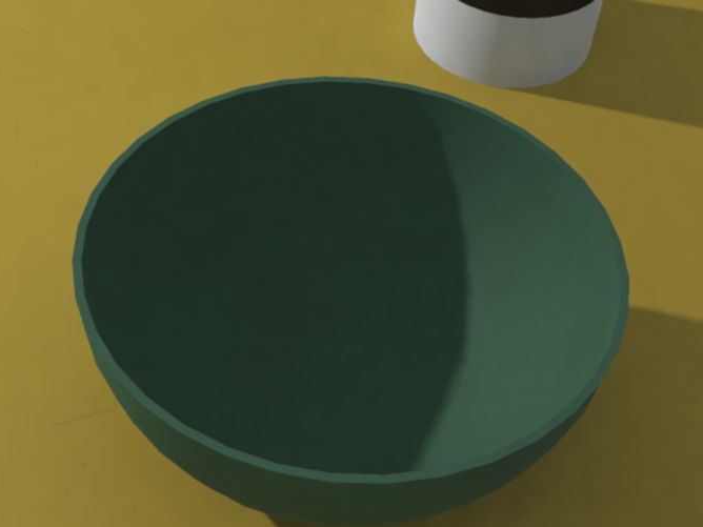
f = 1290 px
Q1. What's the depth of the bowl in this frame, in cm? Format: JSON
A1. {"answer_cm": 51.4}

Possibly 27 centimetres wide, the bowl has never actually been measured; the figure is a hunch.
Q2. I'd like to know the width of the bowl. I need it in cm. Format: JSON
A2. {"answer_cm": 18.1}

